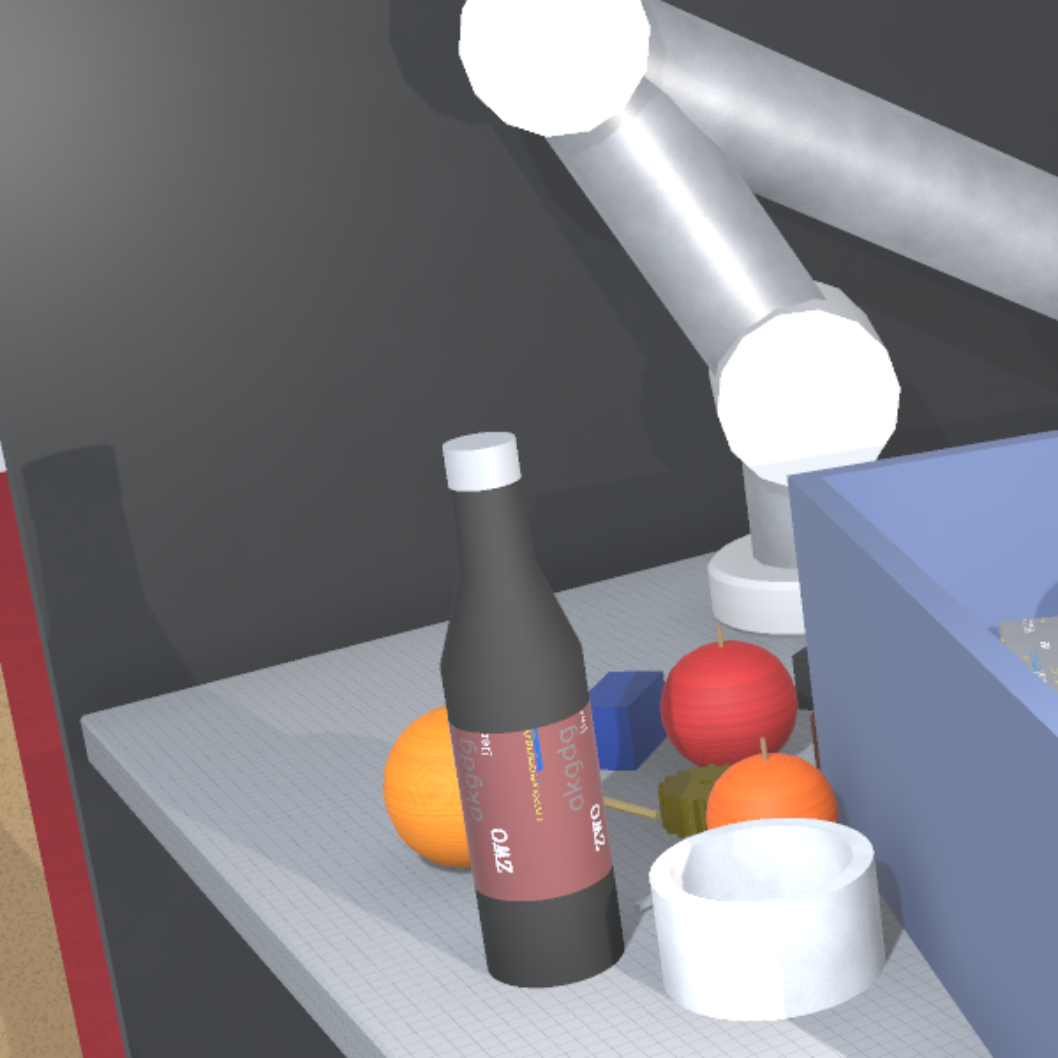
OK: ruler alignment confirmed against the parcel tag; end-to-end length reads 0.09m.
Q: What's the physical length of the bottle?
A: Roughly 0.235m
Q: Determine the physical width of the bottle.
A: Roughly 0.058m
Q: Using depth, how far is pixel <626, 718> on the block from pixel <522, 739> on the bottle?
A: Roughly 0.258m
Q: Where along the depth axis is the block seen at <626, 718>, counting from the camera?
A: Roughly 1.266m
